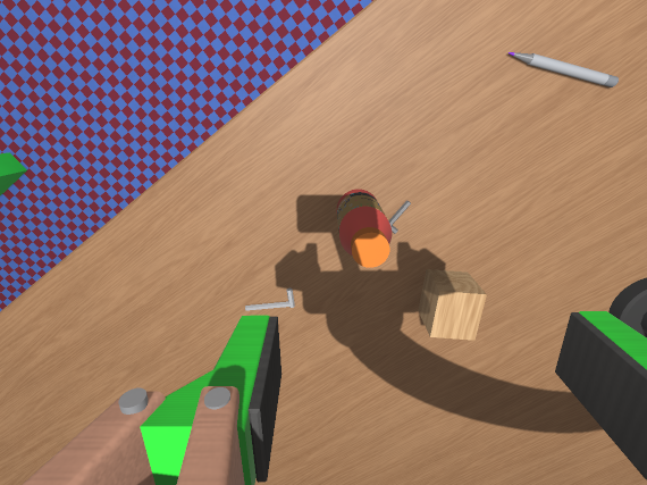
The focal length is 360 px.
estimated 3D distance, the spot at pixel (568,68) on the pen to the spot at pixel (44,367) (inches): 27.2
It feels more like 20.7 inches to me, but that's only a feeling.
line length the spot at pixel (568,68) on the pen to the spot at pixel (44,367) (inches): 27.2
